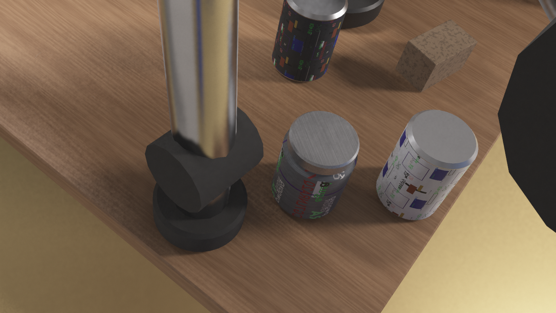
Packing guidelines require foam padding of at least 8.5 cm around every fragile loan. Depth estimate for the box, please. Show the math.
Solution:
Actual span ≈ 10.1 cm
Opposite edges: (401, 74), (469, 34)
Span in the image = √((469 - 401)² + (74 - 34)²) = 79 px
Focal length ≈ 580 px
Distance = focal length · actual span / span in the image = 580 · 10.1 / 79 = 74.2 cm
